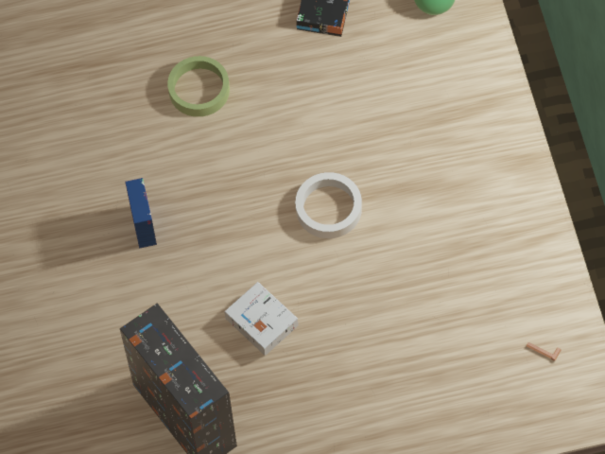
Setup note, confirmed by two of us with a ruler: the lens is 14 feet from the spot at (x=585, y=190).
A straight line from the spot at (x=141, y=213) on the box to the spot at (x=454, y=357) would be 1.6 feet long.
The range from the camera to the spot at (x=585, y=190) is 14 feet.
